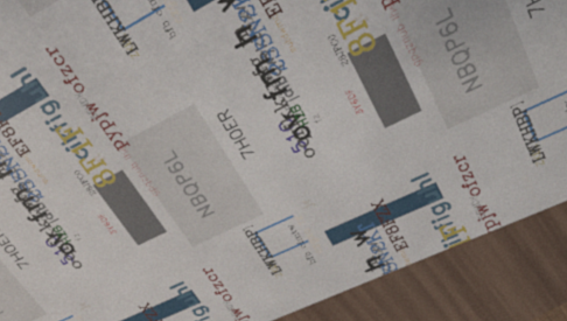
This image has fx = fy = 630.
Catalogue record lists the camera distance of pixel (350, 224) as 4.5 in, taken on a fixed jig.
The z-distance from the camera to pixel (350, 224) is 4.5 in.
